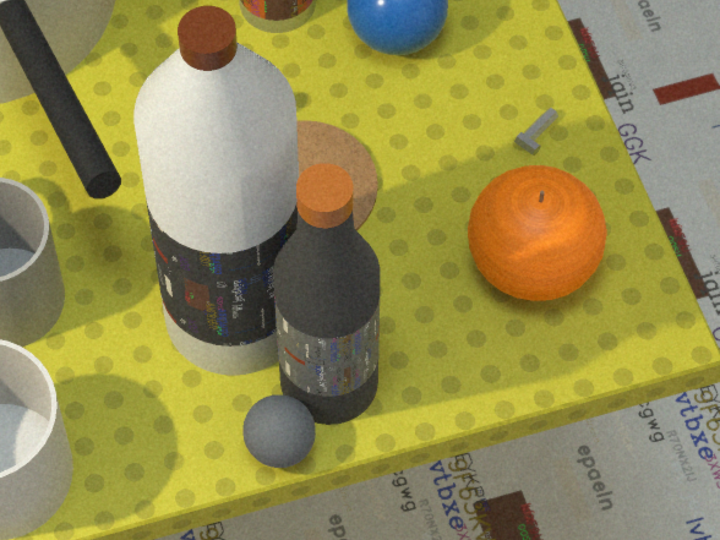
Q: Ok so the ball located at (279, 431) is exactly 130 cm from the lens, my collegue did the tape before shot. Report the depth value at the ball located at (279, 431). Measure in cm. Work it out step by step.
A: Distance from the camera = 130.0 cm (given)
So the depth is 130.0 cm.
